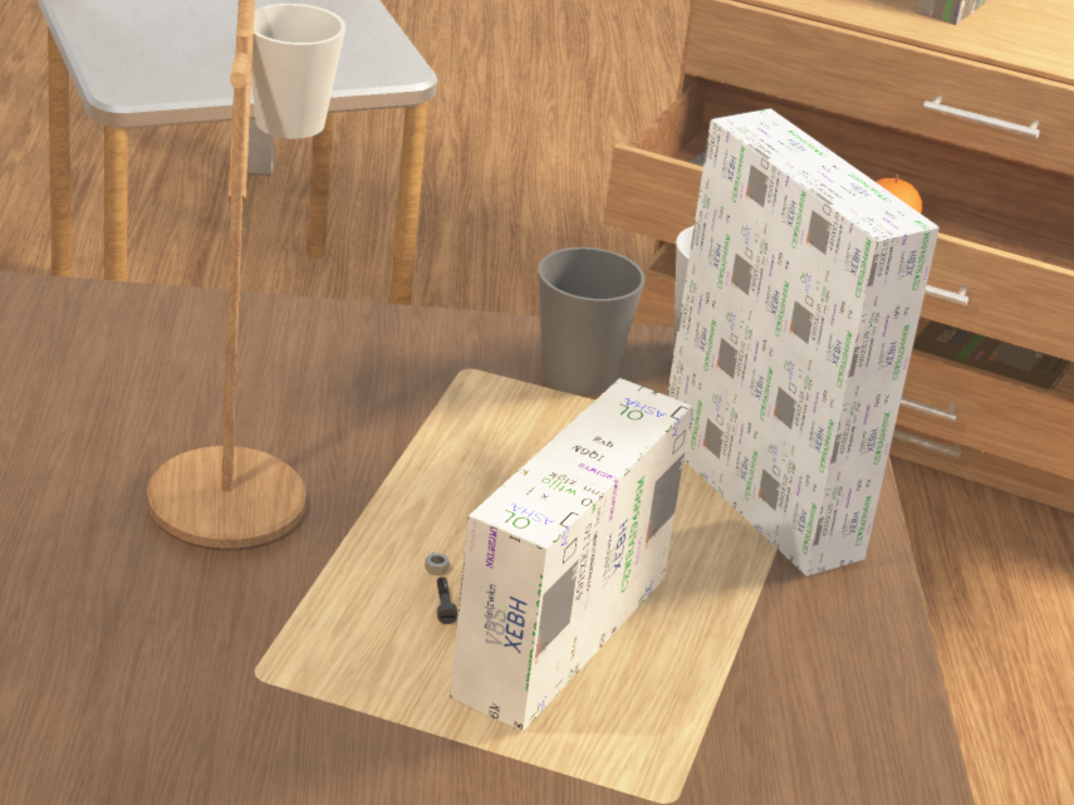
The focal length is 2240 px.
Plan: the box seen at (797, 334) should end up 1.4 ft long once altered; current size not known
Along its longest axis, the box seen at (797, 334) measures 1 ft.
